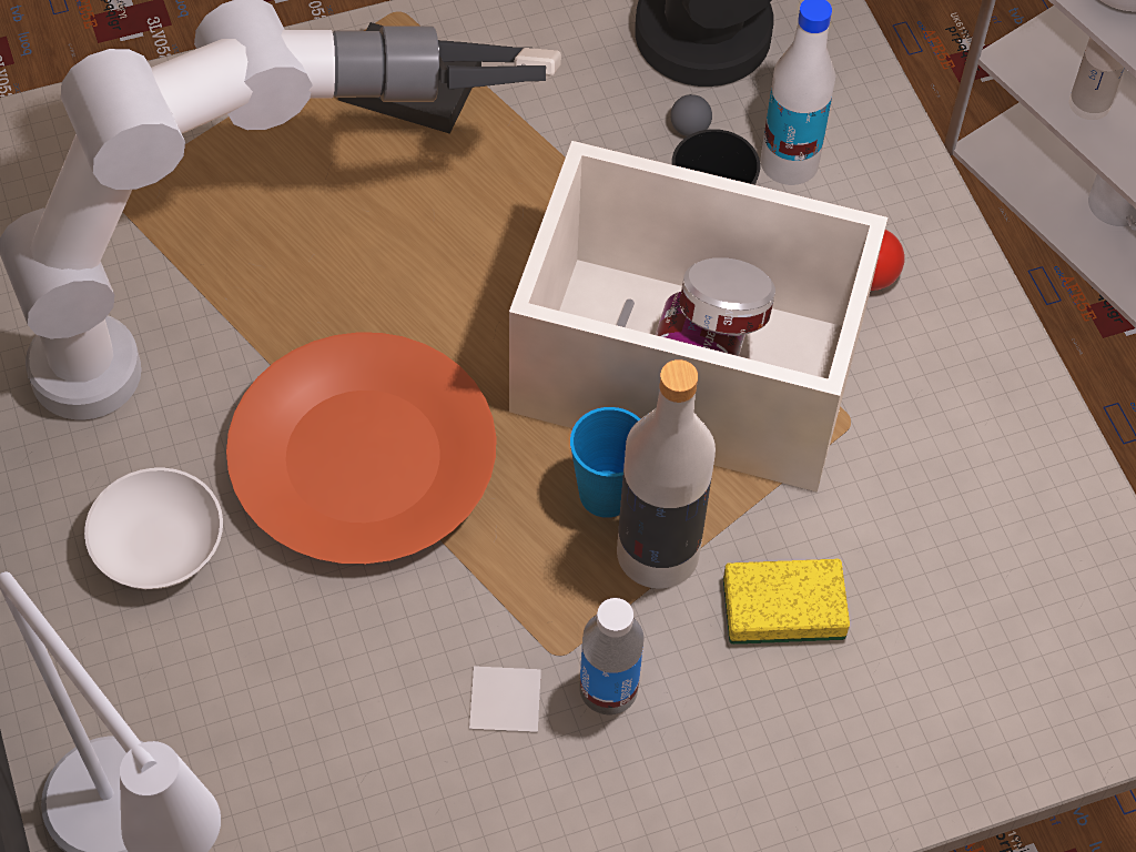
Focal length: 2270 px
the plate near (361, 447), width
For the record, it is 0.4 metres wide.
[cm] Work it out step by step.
Actual size = 40.0 cm, as given
No estimate is needed, so the answer is 40.0 cm.
